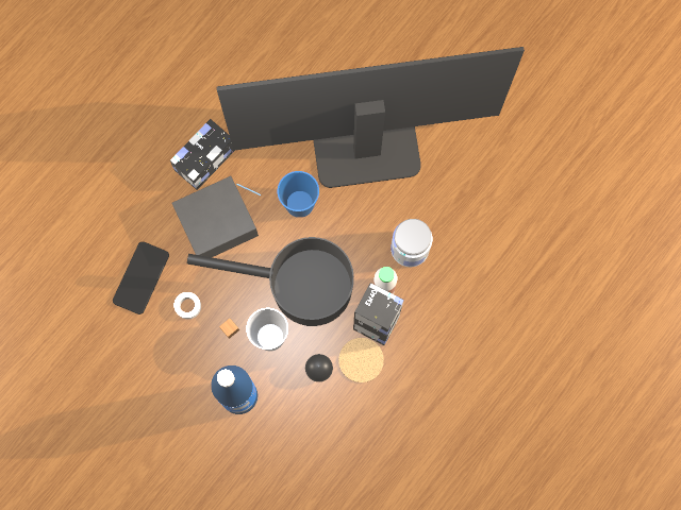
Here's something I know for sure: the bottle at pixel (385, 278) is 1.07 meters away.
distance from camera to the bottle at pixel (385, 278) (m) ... 1.07
